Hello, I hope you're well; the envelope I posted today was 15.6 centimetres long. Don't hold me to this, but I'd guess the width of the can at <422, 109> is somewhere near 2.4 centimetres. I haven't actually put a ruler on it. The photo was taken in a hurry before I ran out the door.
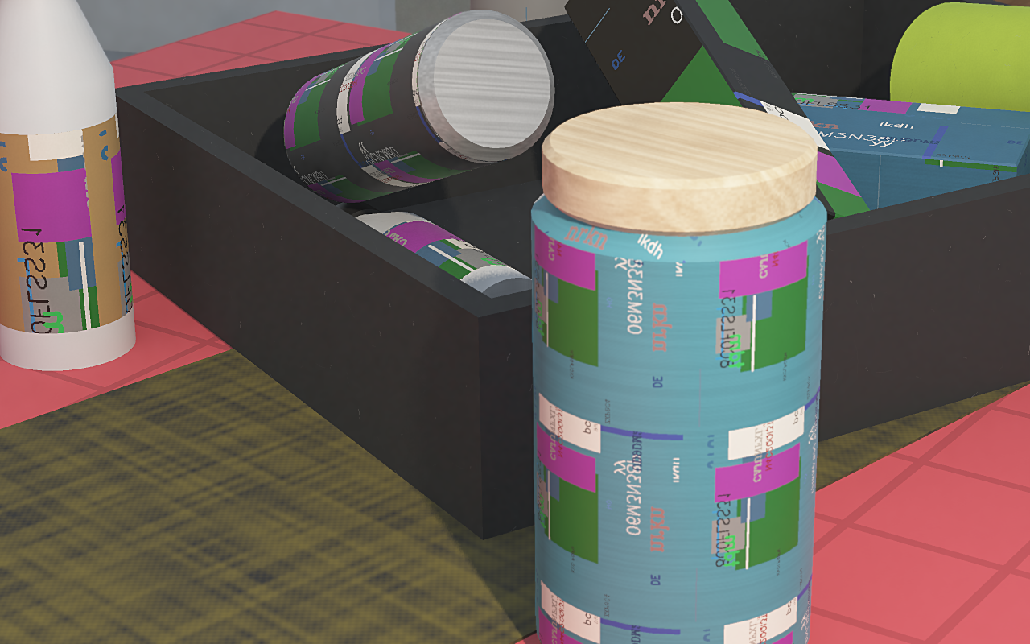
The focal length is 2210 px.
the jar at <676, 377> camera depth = 55.8 centimetres
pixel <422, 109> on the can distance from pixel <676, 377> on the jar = 22.6 centimetres
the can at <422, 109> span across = 5.2 centimetres
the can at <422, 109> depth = 75.5 centimetres
